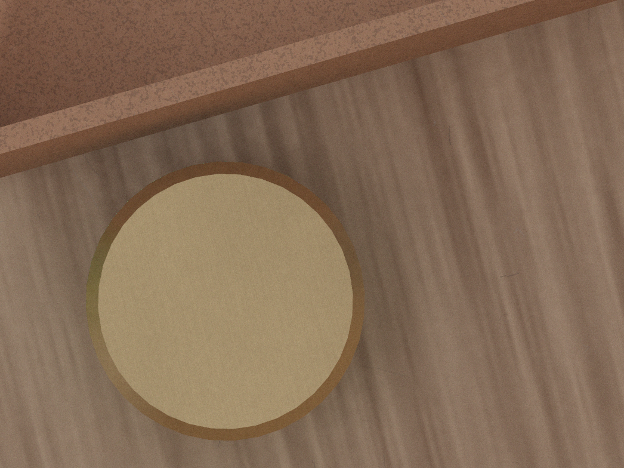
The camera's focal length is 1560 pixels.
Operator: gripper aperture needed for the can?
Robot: 84 millimetres
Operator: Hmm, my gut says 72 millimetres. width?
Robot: 84 millimetres
